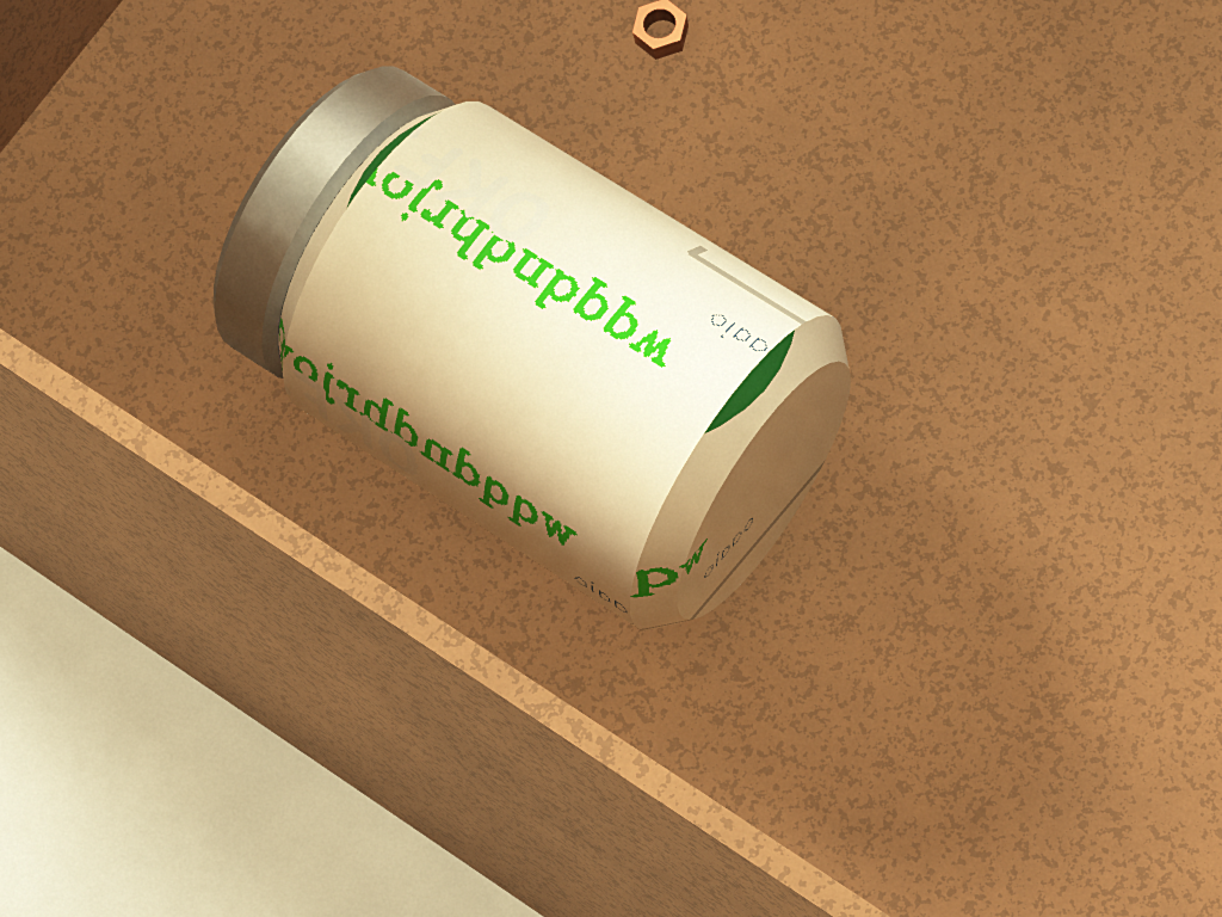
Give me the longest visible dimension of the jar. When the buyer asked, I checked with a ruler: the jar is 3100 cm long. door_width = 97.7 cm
It looks closer to 11.6 cm, so I'd double-check that 3100 cm.
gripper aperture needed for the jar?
It measures about 6.5 cm.
